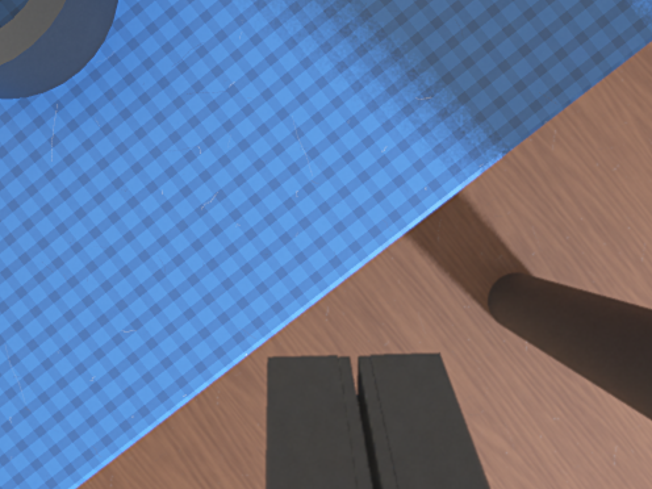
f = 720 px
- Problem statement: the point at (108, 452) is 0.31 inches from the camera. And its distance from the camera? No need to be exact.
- 0.31 inches can't be right. It looks like about 12 inches.
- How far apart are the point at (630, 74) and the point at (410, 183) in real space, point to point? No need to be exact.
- Approximately 37 inches.
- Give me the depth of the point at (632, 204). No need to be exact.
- I'd say 44 inches.
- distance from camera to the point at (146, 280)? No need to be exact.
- Roughly 12 inches.
